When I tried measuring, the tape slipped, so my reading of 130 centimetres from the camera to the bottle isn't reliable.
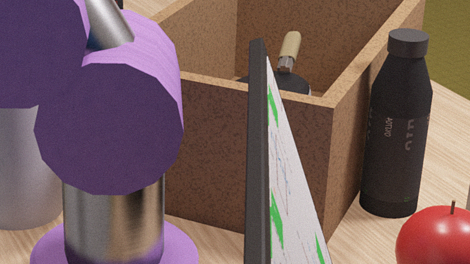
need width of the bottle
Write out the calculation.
Depth ~ 73.6 cm
Edges: (367, 119), (428, 127)
Size in the image = sqrt((428 - 367)**2 + (127 - 119)**2) = 62 px
Focal length ~ 950 px
Actual size = depth * size in the image / focal length = 73.6 * 62 / 950 = 4.8 cm
